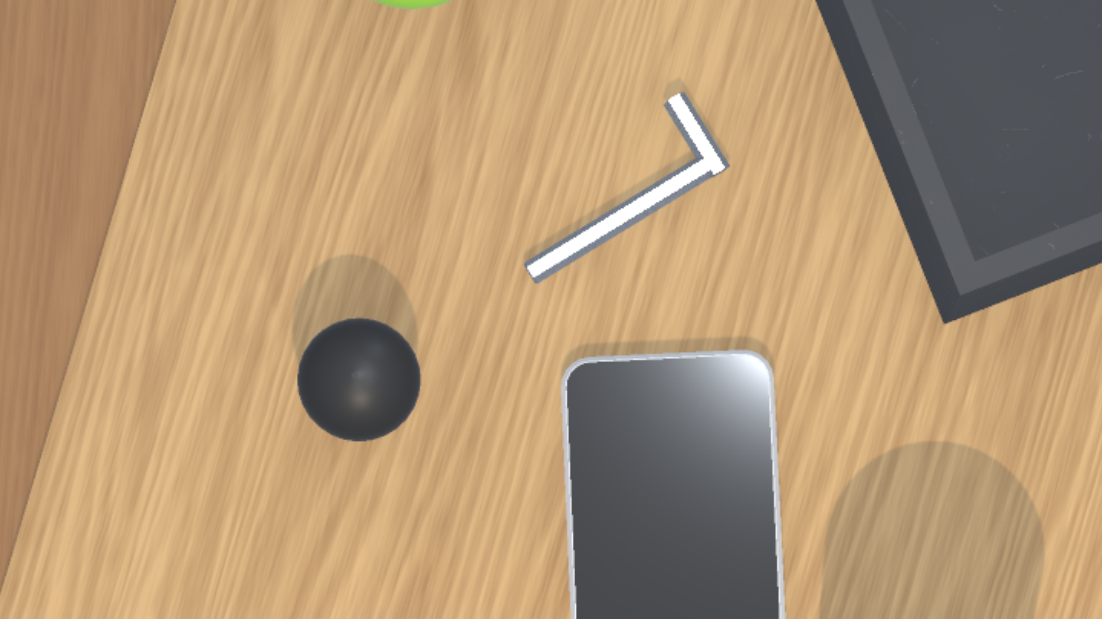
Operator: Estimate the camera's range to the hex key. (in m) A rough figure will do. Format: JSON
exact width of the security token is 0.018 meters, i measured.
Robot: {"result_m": 1.8}
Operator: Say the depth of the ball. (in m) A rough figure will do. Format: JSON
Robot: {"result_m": 1.7}
